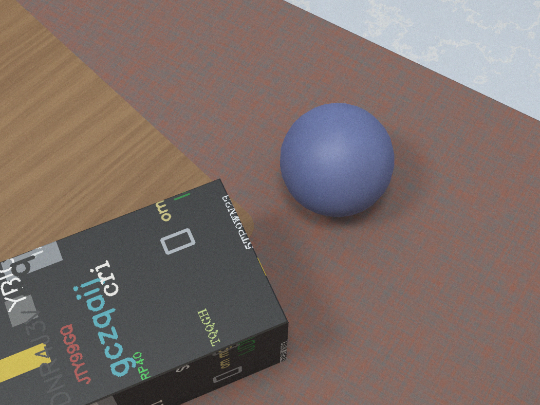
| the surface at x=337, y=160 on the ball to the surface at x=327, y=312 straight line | 9 centimetres |
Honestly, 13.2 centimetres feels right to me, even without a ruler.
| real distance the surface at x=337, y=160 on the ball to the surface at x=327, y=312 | 9 centimetres |
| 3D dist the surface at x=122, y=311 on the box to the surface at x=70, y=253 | 4.4 centimetres |
